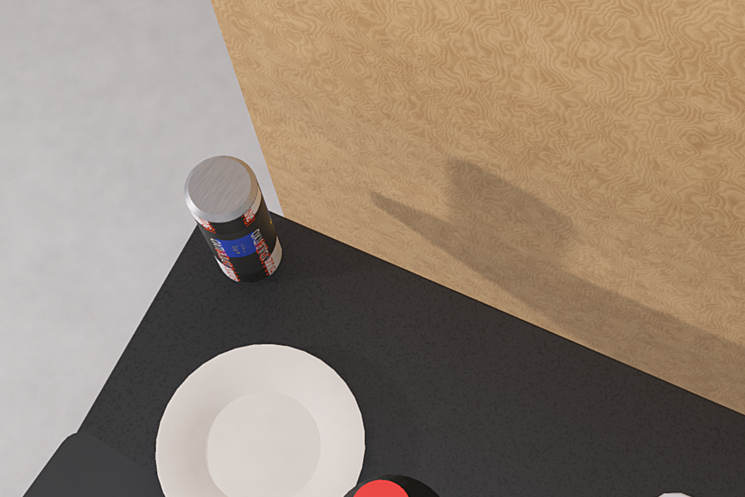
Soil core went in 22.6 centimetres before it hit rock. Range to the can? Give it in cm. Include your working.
Actual size ≈ 5.1 cm
Edges: (204, 235), (265, 203)
Size in pixels = sqrt((265 - 204)^2 + (235 - 203)^2) = 69 px
Focal length ≈ 1060 px
Depth = focal length * actual size / size in pixels = 1060 * 5.1 / 69 = 78.3 cm
